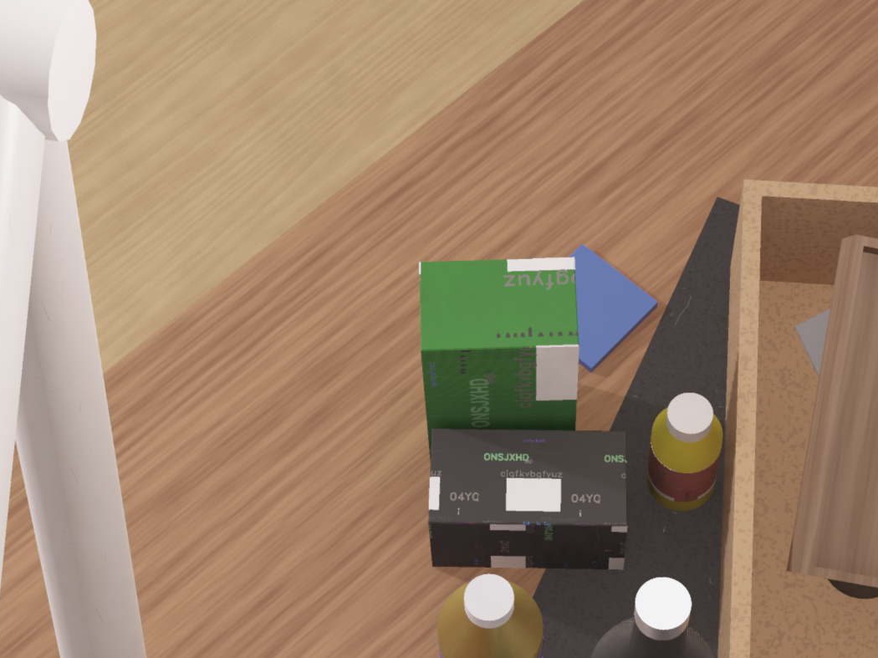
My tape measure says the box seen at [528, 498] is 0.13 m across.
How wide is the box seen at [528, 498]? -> 0.13 m
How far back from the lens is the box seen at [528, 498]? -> ~1.54 m
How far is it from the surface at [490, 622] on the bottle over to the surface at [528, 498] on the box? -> ~0.15 m
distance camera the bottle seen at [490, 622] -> ~1.41 m
